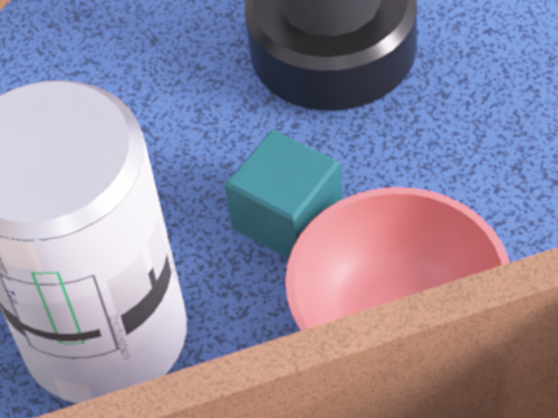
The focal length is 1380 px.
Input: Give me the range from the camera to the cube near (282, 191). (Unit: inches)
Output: 21.3 inches.
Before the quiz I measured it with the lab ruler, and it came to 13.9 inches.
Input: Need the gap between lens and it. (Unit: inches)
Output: Using the given value, 13.9 inches.
